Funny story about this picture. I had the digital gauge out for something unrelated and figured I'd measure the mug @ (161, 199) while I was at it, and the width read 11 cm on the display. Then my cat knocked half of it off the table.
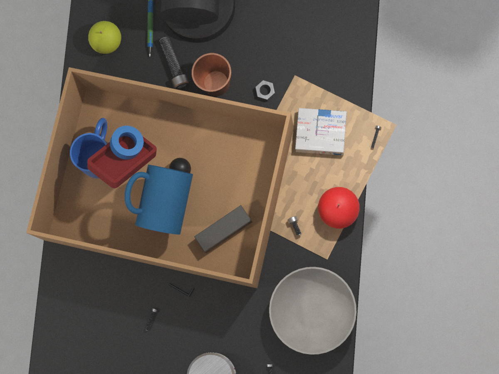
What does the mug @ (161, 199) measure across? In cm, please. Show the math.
True size: about 11.0 cm (as stated)
There's nothing to calculate: the width is 11.0 cm.
